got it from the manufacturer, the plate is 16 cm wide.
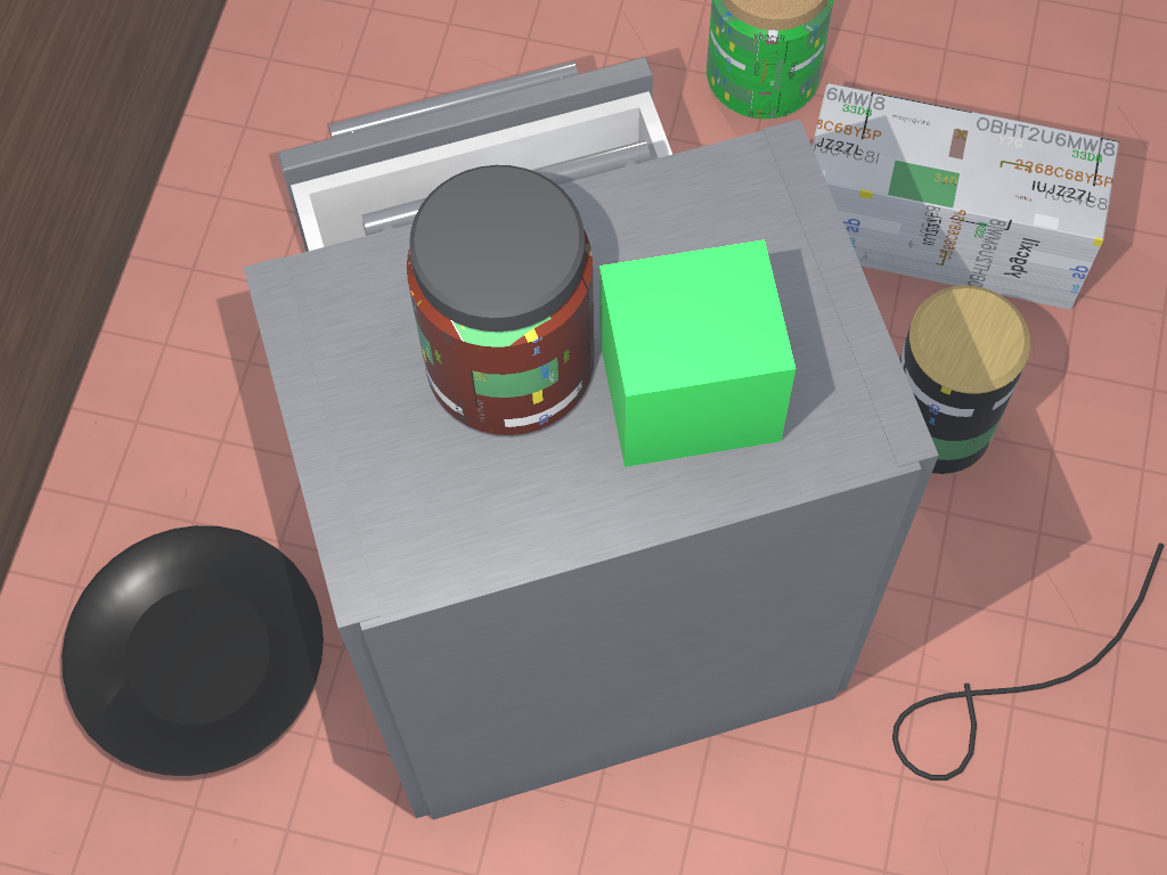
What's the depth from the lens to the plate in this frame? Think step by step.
True size ≈ 16.0 cm (from the question)
Opposite edges: (72, 710), (311, 591)
Size in the image = sqrt((311 - 72)^2 + (710 - 591)^2) = 267 px
Focal length ≈ 1930 px
Depth = focal length * true size / size in the image = 1930 * 16.0 / 267 = 115.7 cm
